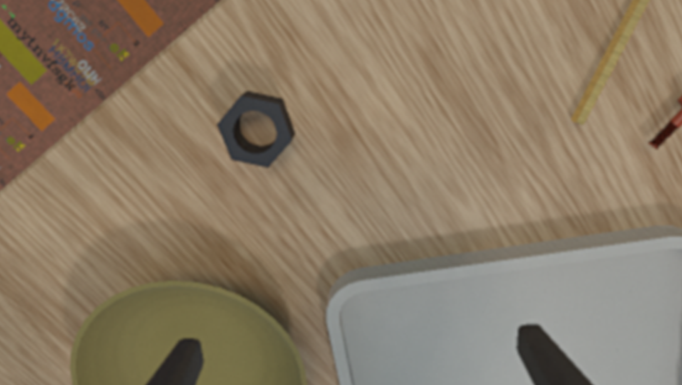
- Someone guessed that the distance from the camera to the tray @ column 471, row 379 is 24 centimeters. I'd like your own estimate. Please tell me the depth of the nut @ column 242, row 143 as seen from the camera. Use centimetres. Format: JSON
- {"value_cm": 26.9}
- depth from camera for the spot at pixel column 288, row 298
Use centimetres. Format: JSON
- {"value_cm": 30.9}
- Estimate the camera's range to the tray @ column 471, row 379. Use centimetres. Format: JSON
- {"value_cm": 32.2}
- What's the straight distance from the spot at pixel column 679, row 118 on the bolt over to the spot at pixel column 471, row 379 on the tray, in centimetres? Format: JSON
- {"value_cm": 18.3}
